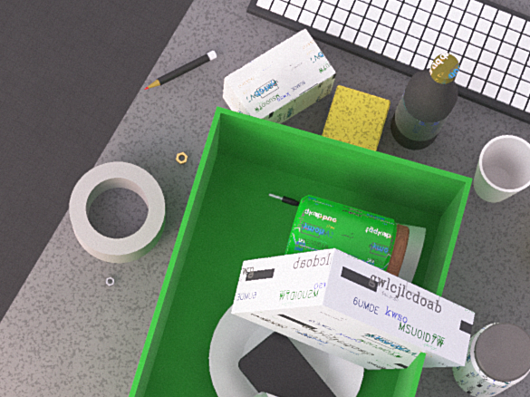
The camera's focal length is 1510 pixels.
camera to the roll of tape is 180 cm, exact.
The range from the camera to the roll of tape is 180 cm.
